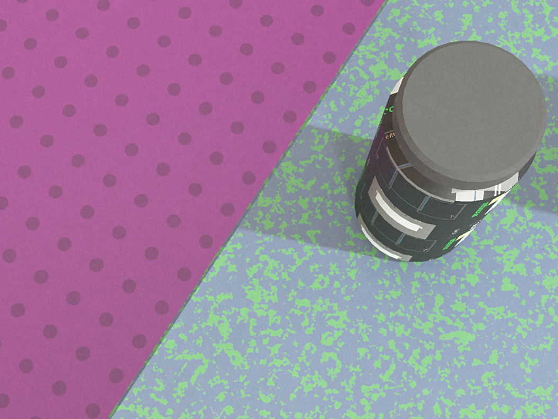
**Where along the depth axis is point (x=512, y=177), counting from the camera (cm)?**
36.2 centimetres

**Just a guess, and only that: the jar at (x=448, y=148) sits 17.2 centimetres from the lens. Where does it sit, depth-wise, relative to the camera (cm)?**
34.6 centimetres

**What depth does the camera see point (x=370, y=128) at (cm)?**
49.9 centimetres

